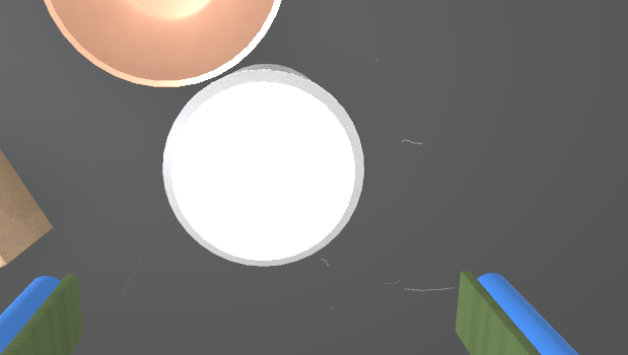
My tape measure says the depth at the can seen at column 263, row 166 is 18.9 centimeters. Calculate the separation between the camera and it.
18.9 centimeters

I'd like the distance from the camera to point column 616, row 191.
32 centimeters

